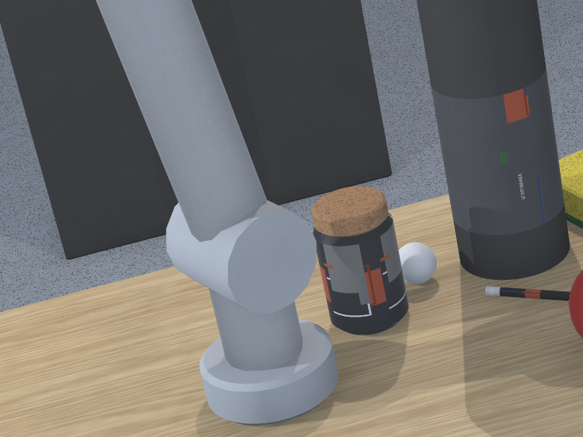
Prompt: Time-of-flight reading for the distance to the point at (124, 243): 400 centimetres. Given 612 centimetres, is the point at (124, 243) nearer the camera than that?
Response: yes

